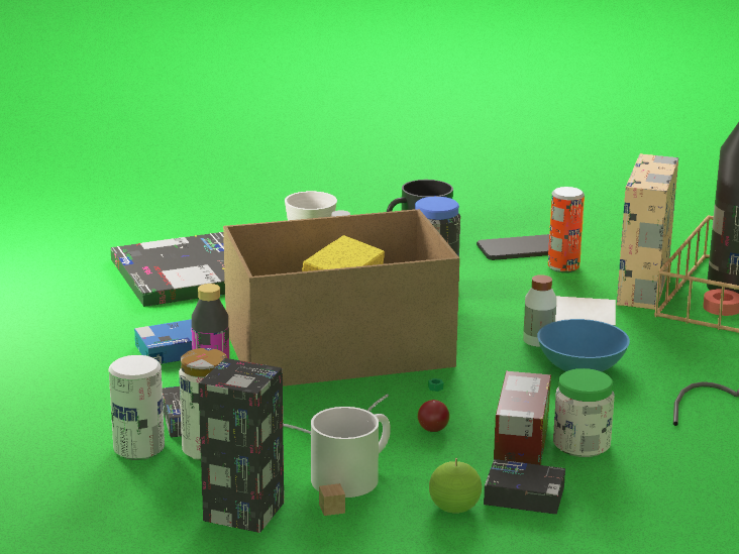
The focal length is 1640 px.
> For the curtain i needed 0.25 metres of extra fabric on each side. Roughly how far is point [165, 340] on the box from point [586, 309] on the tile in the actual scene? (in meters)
roughly 0.66 metres
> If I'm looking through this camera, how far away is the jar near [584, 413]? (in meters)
roughly 2.09 metres
